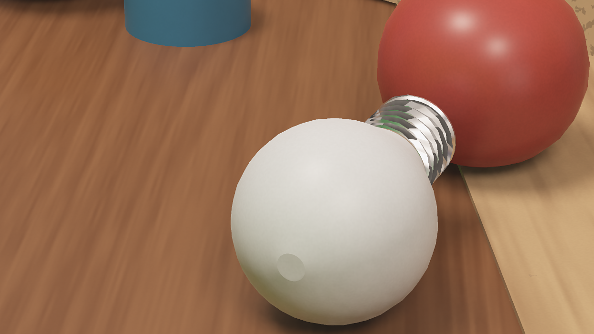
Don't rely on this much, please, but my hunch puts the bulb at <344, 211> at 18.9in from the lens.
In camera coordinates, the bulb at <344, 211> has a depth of 14.6in.
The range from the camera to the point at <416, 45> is 17.8in.
